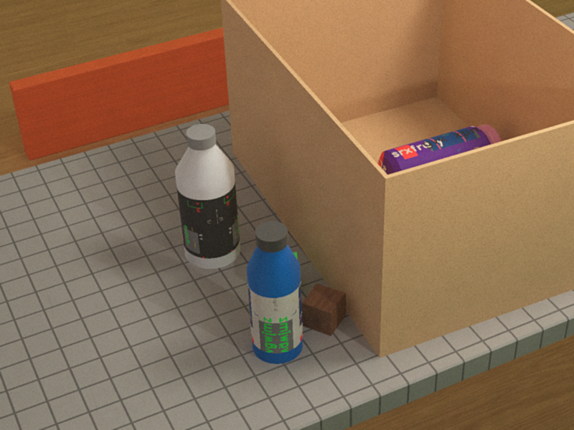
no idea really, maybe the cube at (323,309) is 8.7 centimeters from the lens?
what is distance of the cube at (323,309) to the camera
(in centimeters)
102.3 centimeters
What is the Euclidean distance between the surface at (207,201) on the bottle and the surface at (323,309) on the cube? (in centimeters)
16.8 centimeters
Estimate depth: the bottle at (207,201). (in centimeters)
107.1 centimeters
